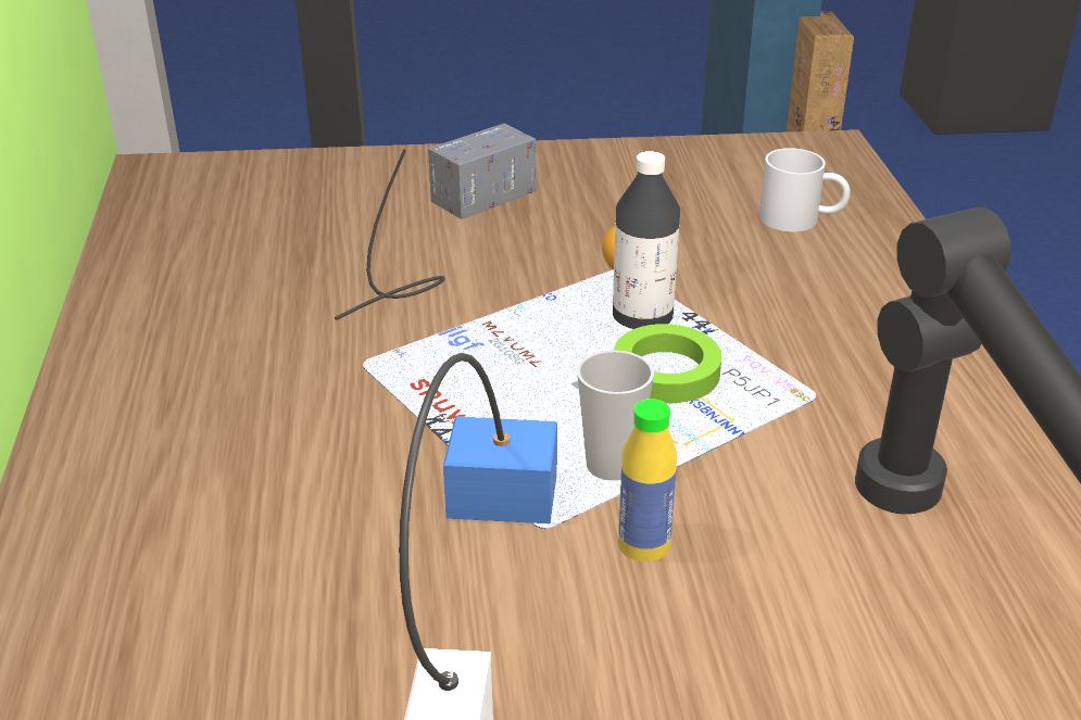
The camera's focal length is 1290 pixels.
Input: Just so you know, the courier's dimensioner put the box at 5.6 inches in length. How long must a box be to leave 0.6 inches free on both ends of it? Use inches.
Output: Going by the figure you gave, it's 6.8 inches.
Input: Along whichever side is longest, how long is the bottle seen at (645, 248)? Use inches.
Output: 7.8 inches.
